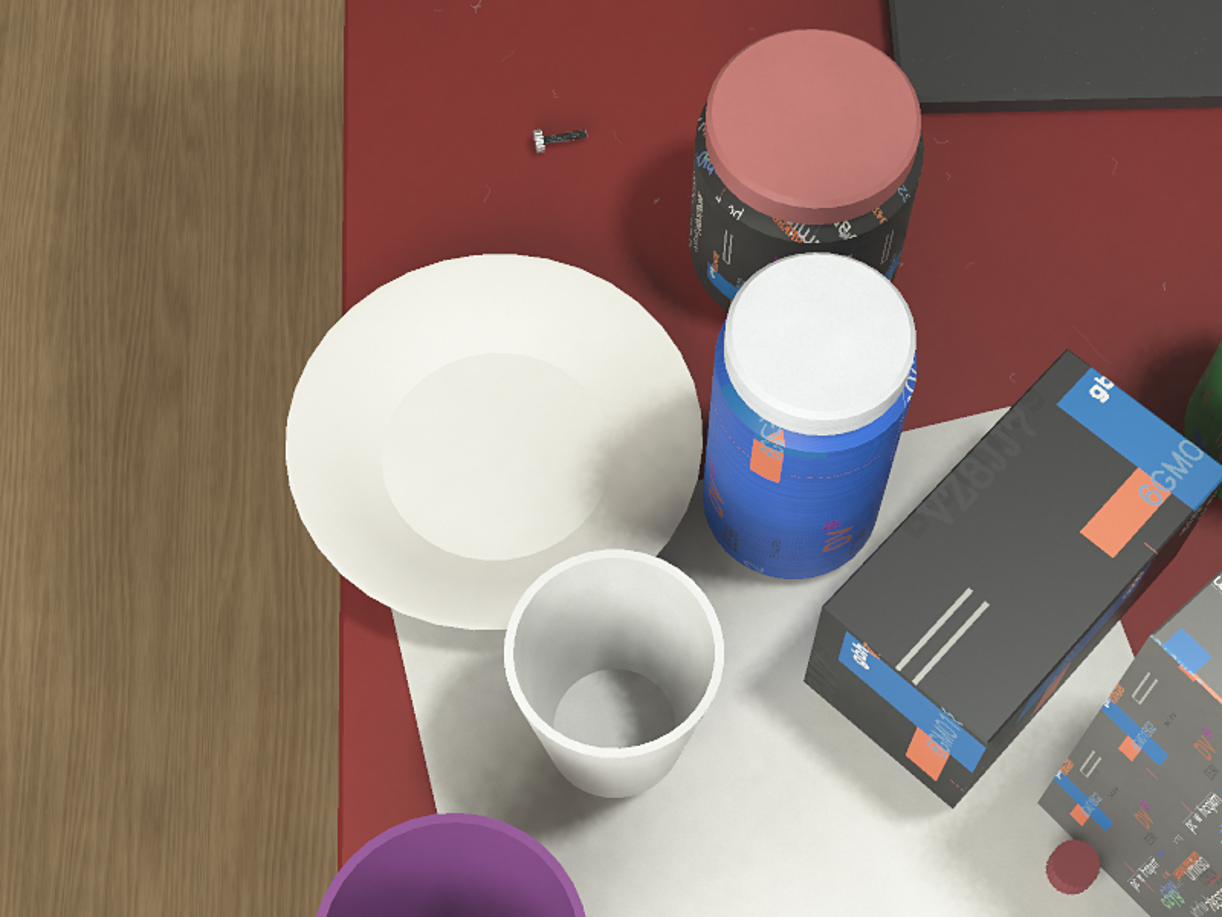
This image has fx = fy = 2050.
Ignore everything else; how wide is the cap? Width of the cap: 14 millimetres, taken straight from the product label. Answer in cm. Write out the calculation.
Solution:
Physical span = 1.4 cm (from the question)
There's nothing to calculate: the width is 1.4 cm.
